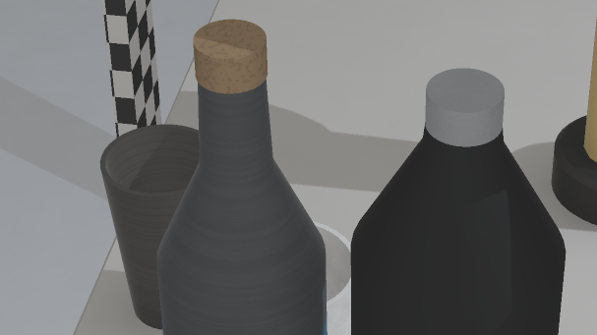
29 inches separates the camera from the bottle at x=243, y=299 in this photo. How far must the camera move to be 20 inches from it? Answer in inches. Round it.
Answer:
9
